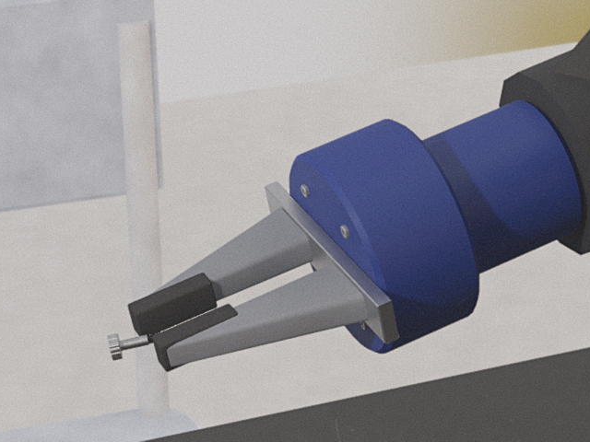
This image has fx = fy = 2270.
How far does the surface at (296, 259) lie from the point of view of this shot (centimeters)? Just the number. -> 86.1
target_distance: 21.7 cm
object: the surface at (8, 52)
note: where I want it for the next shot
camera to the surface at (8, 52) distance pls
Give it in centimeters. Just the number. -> 191.6
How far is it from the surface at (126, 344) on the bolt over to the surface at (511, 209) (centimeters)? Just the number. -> 15.1
